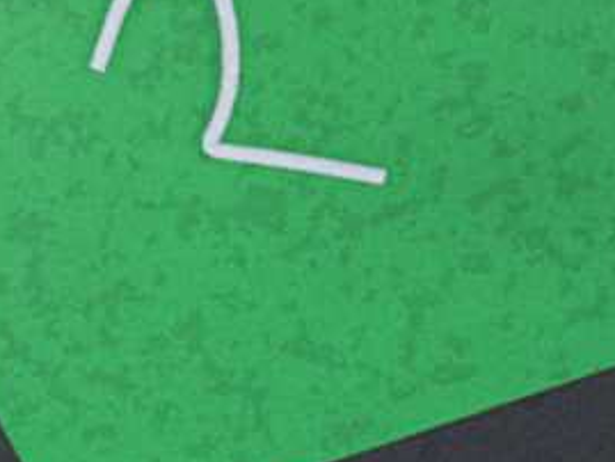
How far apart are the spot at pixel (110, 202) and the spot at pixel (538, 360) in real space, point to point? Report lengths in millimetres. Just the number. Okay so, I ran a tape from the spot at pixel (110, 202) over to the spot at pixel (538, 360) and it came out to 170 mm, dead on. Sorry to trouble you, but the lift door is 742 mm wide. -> 170
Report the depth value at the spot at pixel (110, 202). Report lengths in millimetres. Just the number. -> 353
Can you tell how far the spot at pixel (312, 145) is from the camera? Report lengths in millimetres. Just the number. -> 359
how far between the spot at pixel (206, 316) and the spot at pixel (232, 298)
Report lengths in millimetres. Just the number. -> 11
